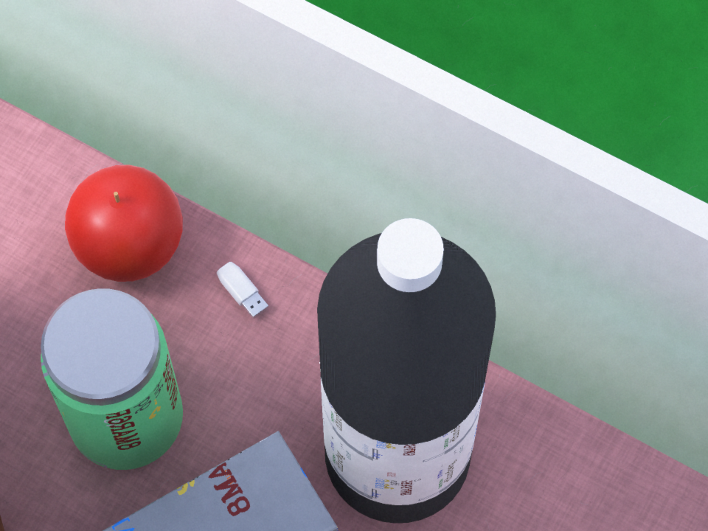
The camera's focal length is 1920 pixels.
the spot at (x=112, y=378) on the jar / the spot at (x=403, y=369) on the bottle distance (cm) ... 19.7
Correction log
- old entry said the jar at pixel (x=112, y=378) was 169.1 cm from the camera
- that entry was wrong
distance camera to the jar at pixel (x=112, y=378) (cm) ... 103.9
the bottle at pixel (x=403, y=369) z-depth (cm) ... 91.7
